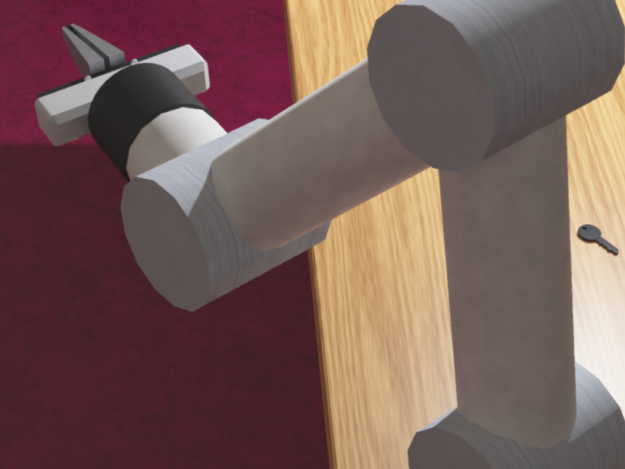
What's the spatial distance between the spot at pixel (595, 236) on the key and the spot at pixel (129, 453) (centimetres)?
92.8 cm
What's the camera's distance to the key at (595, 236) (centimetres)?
133.4 cm
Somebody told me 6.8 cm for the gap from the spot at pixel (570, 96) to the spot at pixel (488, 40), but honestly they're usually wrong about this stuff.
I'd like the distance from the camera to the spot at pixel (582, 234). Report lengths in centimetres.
133.4 cm
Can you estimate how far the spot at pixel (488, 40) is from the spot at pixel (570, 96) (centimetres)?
6.2 cm
